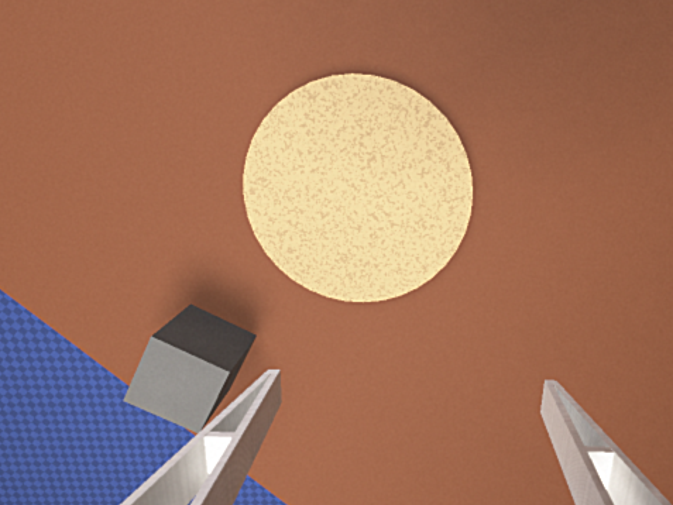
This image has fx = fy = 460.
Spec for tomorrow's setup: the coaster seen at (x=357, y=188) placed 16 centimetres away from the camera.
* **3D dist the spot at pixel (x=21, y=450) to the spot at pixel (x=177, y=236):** 134 centimetres
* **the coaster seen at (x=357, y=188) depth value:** 21 centimetres
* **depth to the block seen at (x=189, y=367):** 22 centimetres
